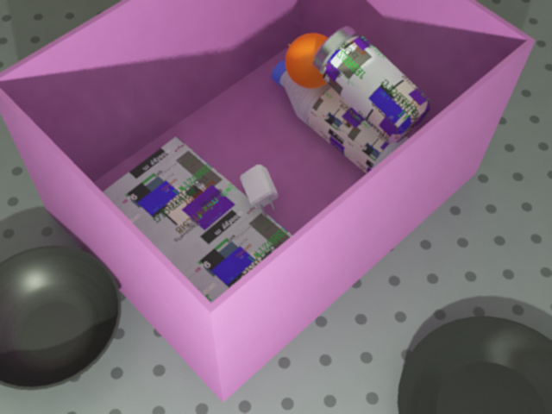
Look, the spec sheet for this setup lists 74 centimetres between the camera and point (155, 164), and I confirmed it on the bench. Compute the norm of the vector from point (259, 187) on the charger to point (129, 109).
~14.9 centimetres
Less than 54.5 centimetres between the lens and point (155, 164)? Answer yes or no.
no
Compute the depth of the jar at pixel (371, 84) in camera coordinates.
~65.4 centimetres
